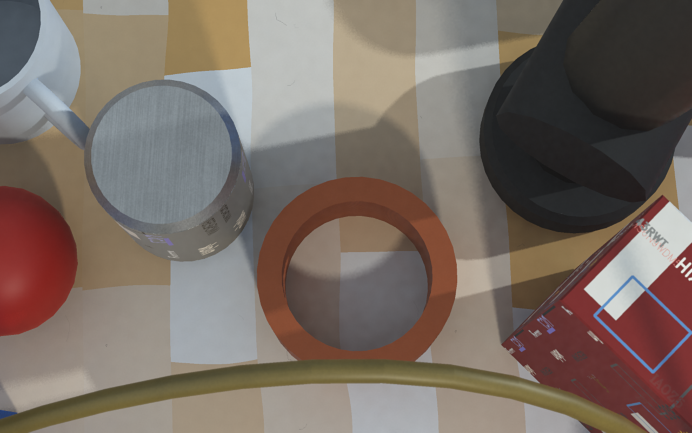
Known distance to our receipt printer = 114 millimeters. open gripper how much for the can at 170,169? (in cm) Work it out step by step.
Depth ≈ 72.1 cm
Edges: (118, 223), (229, 114)
Apparent span = √((229 - 118)² + (223 - 114)²) = 156 px
Focal length ≈ 1540 px
Actual span = depth · apparent span / focal length = 72.1 · 156 / 1540 = 7.3 cm
